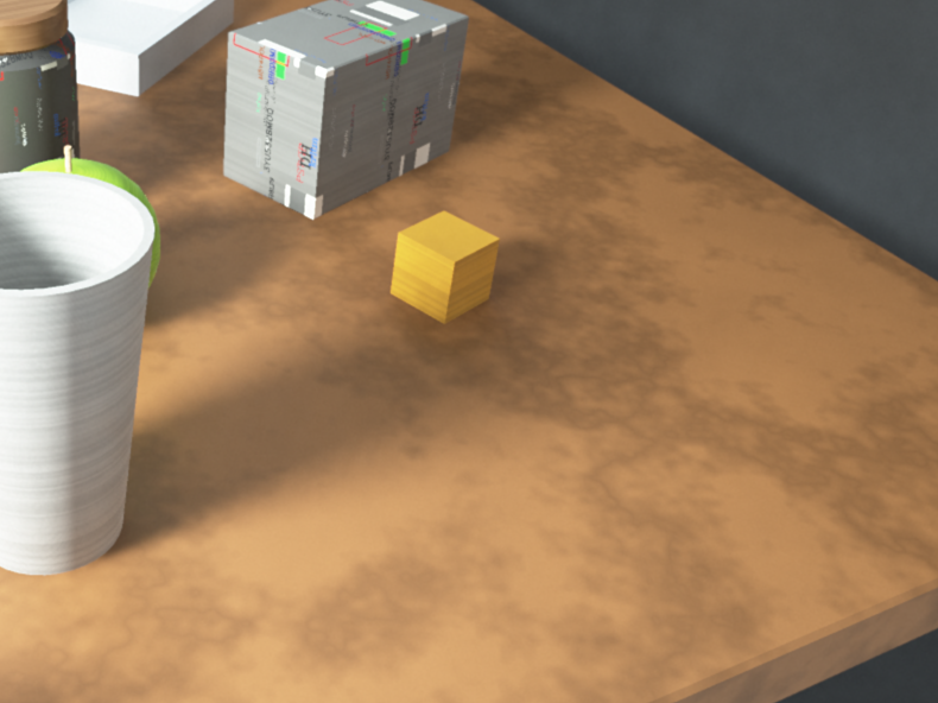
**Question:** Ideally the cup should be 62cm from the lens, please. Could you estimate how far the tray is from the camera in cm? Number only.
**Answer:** 76.7

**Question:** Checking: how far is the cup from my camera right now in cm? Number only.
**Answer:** 31.3

